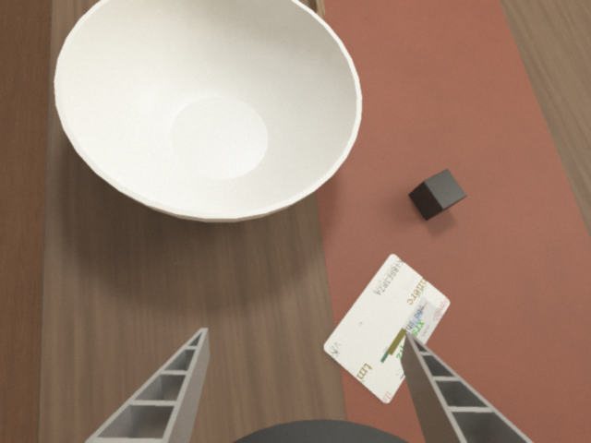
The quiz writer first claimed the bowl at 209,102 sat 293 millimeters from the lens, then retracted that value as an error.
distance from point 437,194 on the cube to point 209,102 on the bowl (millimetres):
183
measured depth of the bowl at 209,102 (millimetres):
286
